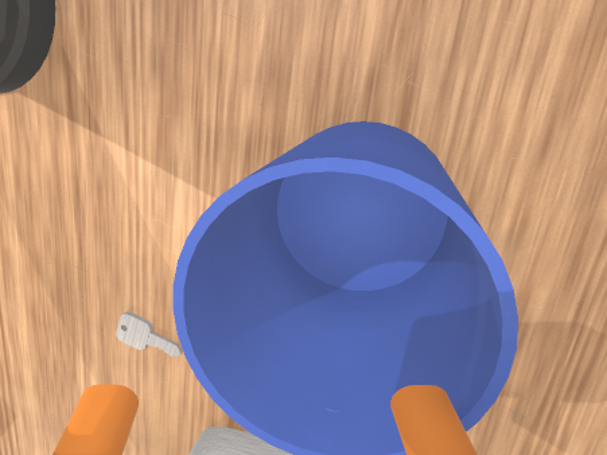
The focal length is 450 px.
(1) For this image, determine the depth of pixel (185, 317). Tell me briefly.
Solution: 11.5 centimetres, roughly.
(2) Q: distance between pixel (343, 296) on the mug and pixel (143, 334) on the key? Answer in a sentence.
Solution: The distance is about 11.9 centimetres.
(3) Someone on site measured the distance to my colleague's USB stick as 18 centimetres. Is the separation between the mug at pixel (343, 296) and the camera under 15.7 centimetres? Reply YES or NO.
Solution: NO.
